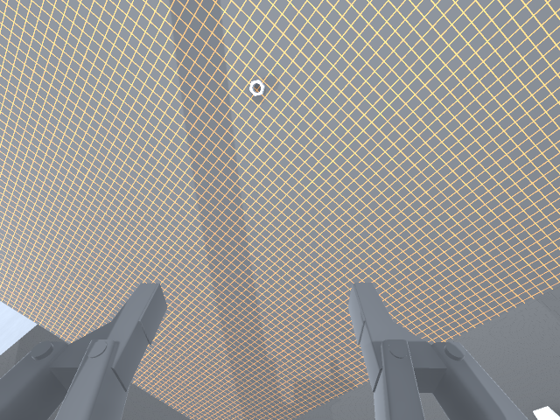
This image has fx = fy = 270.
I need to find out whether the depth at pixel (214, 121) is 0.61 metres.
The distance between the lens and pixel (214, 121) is 0.28 metres.
